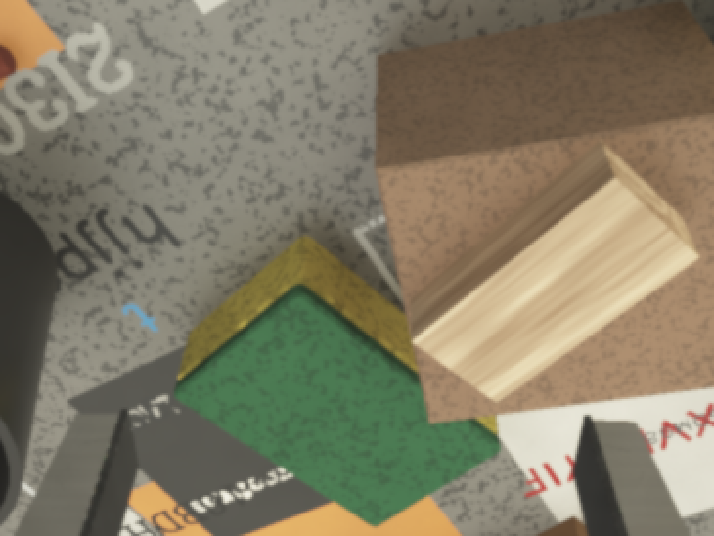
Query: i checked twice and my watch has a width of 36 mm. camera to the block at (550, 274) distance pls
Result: 190 mm
